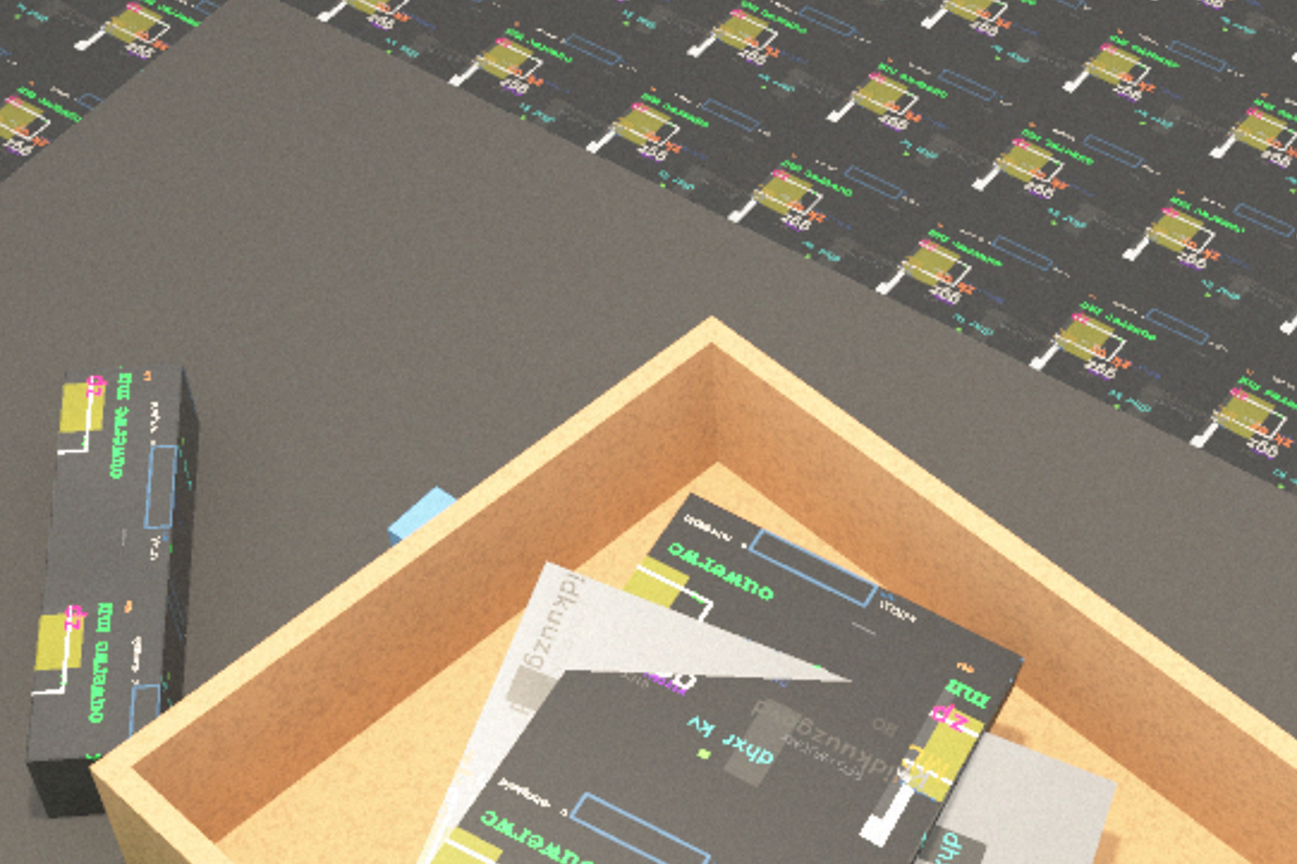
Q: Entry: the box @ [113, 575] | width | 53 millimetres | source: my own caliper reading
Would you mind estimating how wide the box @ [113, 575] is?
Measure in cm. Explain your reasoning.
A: True span = 5.3 cm (your figure)
No estimate is needed, so the answer is 5.3 cm.
